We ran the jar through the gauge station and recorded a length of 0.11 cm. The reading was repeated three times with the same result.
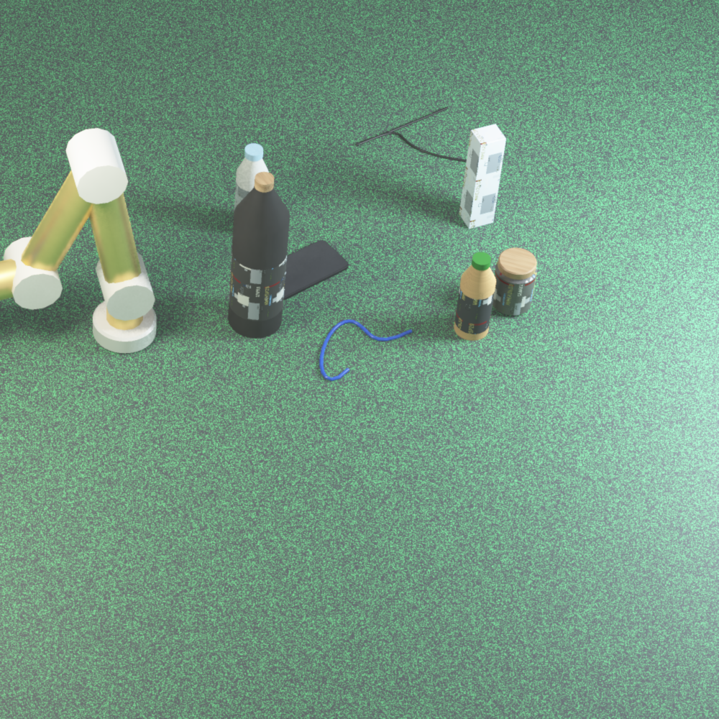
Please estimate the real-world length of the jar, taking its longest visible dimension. About 0.11 meters, going by the photo. Is 0.11 cm a typo?
